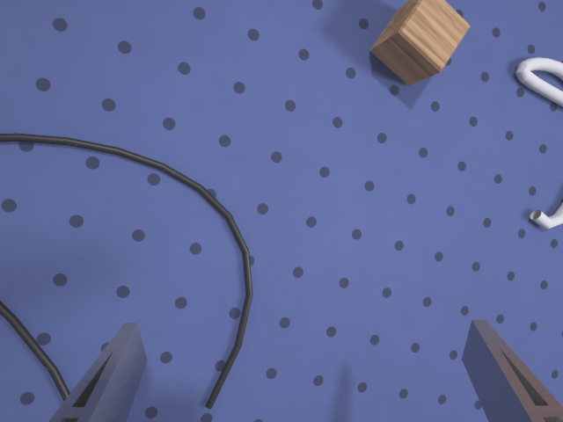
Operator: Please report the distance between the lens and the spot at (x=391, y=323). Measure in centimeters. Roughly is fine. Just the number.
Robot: 21
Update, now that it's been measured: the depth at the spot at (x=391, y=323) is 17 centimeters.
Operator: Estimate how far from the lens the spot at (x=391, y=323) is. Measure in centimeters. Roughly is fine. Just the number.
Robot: 17
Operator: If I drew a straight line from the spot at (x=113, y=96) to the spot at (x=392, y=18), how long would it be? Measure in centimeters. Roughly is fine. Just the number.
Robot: 11
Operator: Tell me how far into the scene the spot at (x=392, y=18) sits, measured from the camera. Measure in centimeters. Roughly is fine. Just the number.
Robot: 16
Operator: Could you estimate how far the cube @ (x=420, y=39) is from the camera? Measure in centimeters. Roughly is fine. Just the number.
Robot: 14
